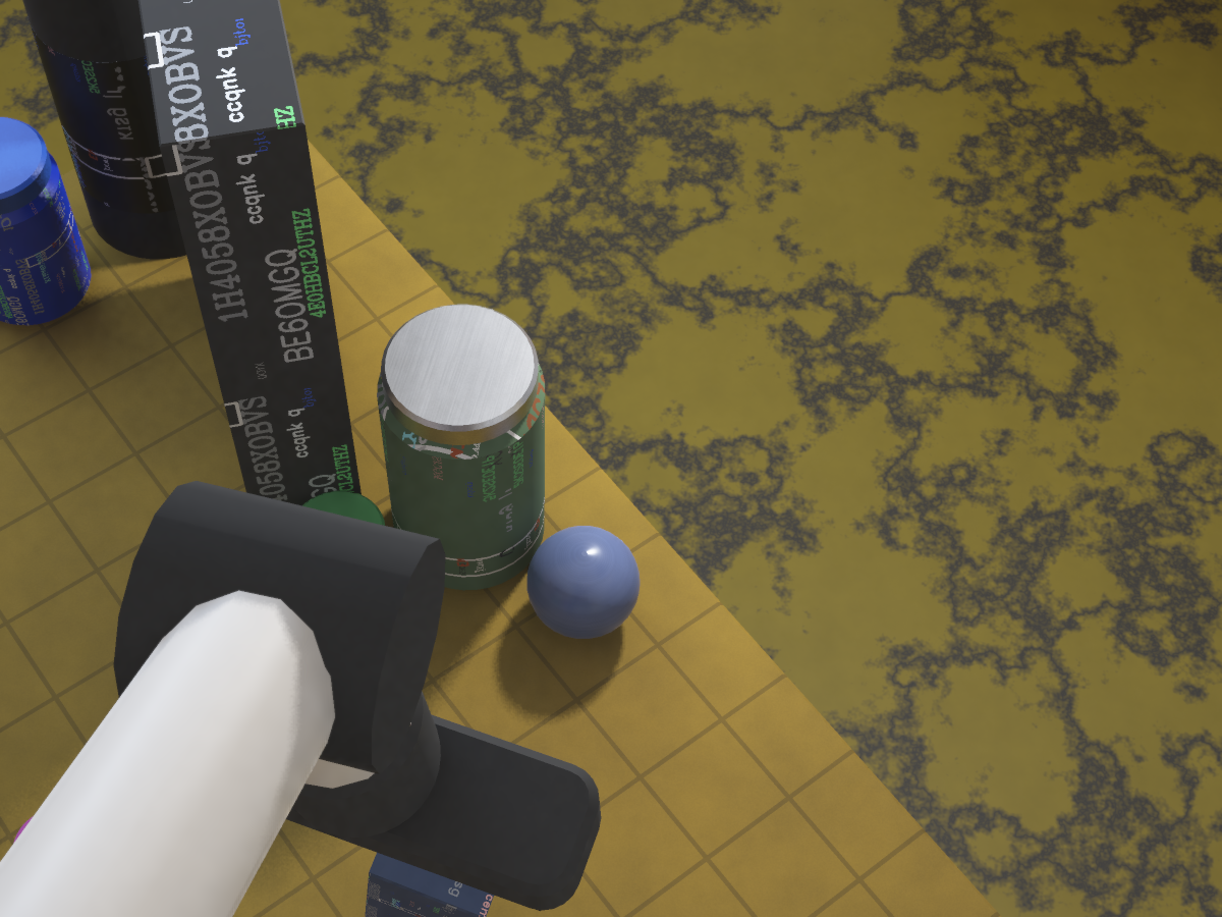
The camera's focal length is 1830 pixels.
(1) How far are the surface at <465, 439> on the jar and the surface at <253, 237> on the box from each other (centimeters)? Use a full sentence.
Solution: The surface at <465, 439> on the jar and the surface at <253, 237> on the box are 13.8 centimetres apart.
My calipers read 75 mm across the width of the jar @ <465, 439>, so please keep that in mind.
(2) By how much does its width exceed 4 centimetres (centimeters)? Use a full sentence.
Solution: That would be 3.5 centimetres.
